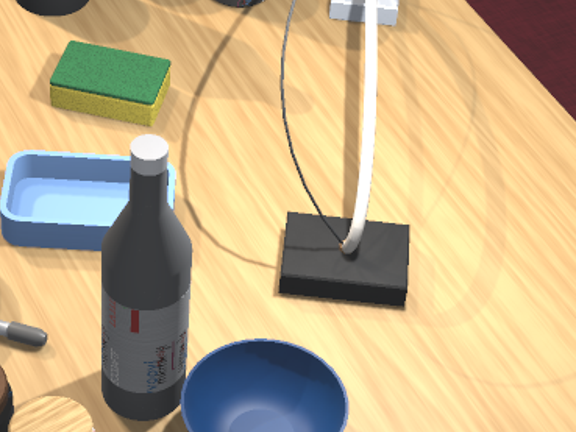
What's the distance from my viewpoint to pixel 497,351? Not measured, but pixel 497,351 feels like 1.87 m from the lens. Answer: 1.56 m
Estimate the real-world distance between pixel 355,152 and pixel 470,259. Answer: 0.19 m
